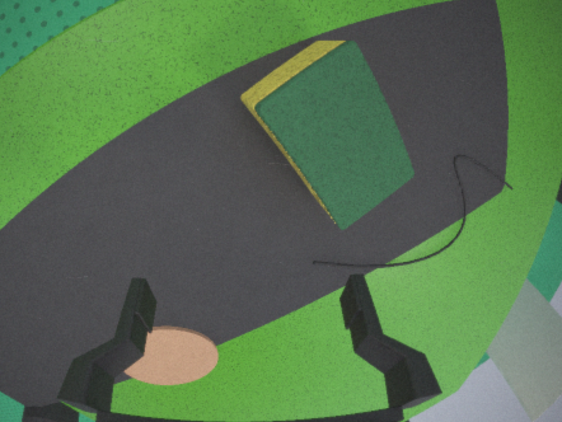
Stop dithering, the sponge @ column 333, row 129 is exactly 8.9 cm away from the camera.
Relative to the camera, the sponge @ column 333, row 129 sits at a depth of 8.9 cm.
